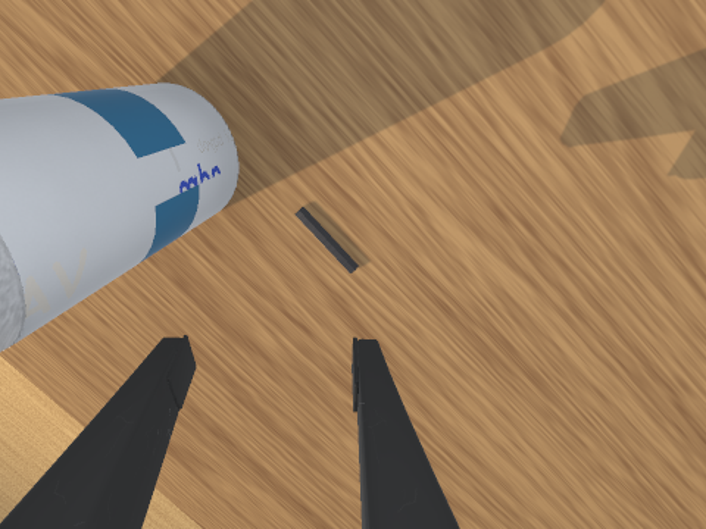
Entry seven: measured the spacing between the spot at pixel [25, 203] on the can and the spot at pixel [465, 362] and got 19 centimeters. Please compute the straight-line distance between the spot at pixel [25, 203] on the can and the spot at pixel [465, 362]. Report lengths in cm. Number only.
19

